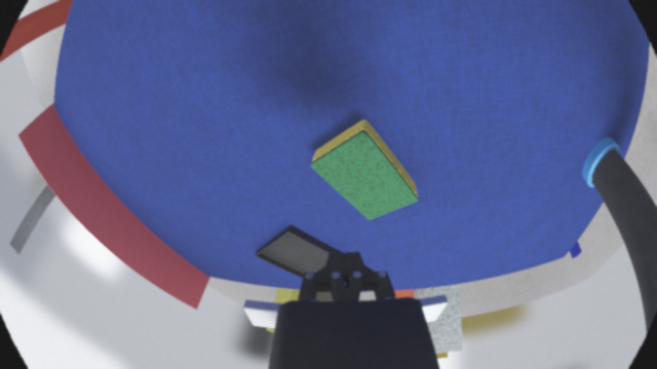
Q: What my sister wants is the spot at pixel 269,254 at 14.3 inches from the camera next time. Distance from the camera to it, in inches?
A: roughly 19 inches
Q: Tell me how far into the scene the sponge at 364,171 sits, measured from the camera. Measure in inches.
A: roughly 9 inches
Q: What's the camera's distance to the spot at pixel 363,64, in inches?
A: roughly 7 inches
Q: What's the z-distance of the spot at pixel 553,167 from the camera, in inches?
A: roughly 7.6 inches
